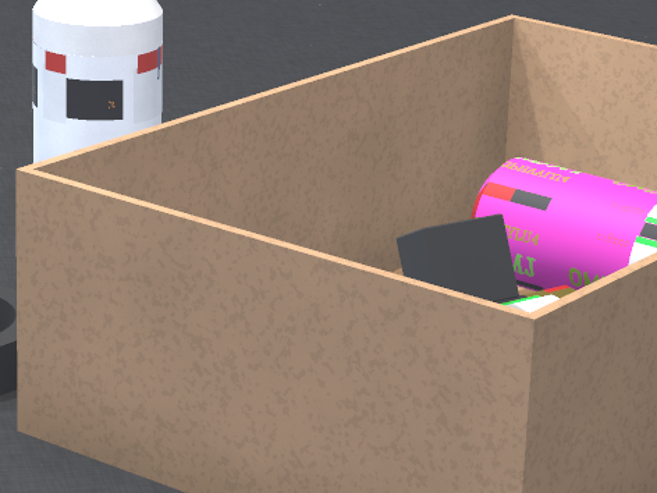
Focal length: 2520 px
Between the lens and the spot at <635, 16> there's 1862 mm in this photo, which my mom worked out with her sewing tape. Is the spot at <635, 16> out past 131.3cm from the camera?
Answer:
yes
